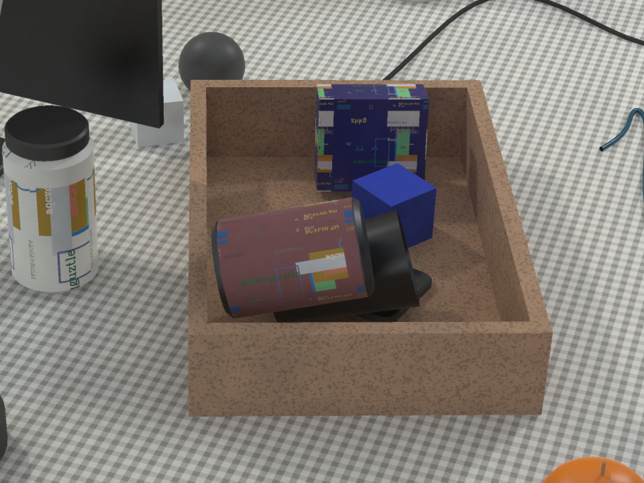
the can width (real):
7 cm
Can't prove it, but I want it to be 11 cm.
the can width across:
7 cm
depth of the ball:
161 cm
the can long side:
11 cm
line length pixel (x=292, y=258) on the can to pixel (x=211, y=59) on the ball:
43 cm
